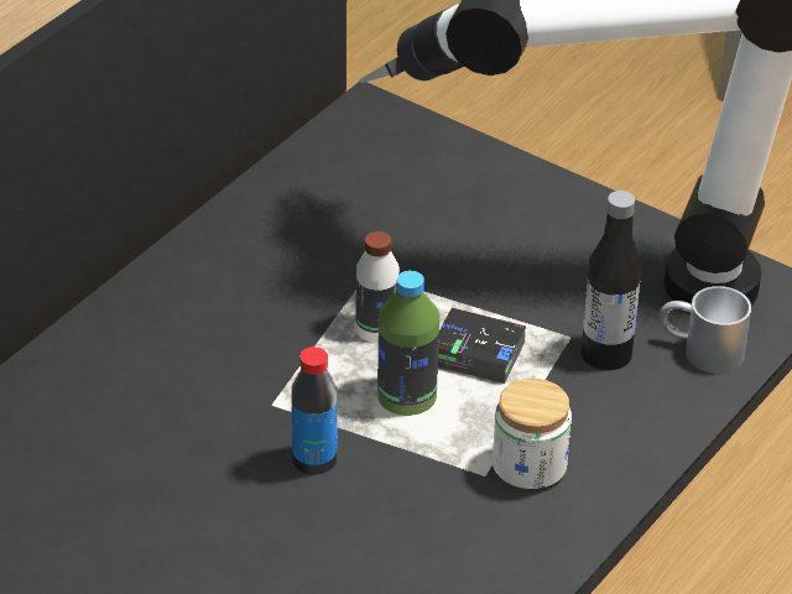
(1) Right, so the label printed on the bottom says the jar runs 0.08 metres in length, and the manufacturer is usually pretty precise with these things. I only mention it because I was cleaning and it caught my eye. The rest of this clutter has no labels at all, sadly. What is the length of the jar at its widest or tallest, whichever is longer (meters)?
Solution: 0.08 metres
